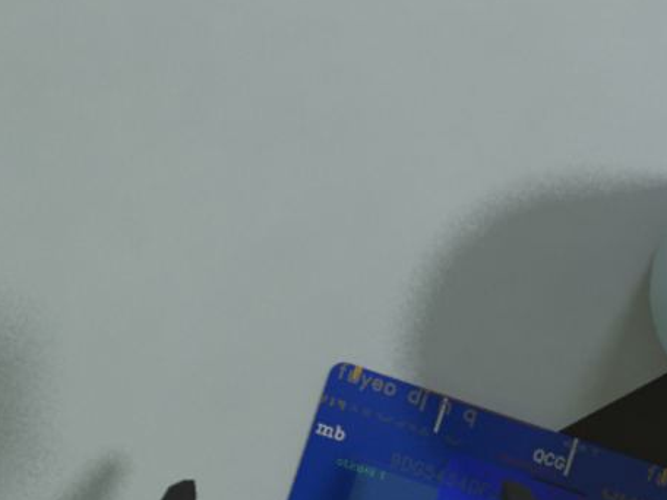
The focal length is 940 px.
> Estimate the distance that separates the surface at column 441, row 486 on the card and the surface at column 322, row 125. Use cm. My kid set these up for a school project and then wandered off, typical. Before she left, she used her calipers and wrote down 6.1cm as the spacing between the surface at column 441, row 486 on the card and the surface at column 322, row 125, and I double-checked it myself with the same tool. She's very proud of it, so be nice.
6.1 cm, going by the figure you gave.
